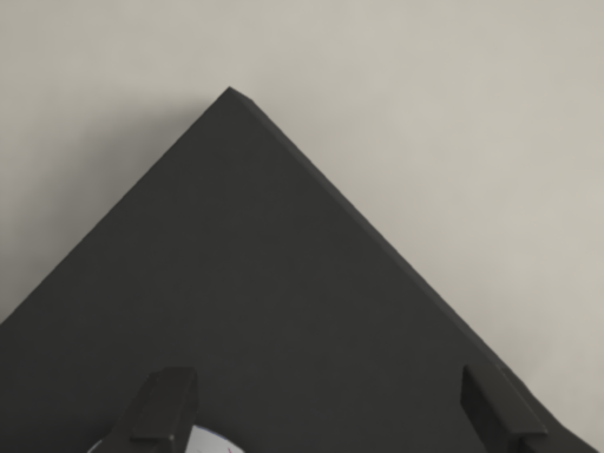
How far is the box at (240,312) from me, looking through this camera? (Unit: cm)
19.2cm.
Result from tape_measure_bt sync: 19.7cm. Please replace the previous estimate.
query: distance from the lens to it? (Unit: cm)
19.7cm.
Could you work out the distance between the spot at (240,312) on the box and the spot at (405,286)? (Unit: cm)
6.2cm.
